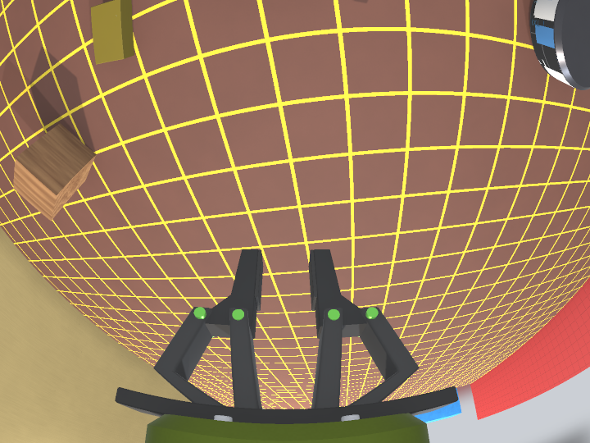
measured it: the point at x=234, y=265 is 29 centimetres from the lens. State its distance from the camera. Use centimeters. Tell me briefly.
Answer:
29 centimetres, going by the figure you gave.
